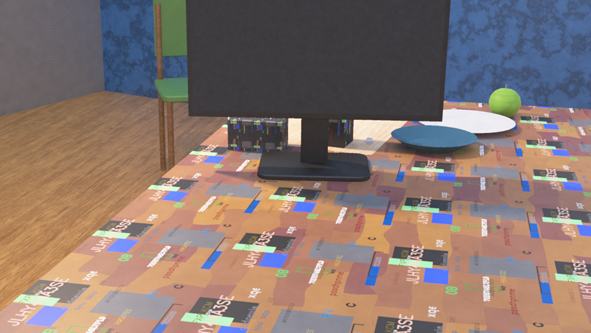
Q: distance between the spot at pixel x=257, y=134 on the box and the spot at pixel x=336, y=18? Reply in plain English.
They're about 0.3 m apart.
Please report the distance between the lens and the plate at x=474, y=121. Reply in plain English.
It's roughly 2 m from the lens.
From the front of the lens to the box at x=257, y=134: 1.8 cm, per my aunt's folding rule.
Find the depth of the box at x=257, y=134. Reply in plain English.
Roughly 1.8 m. The 1.8 cm figure must have the wrong number or unit.
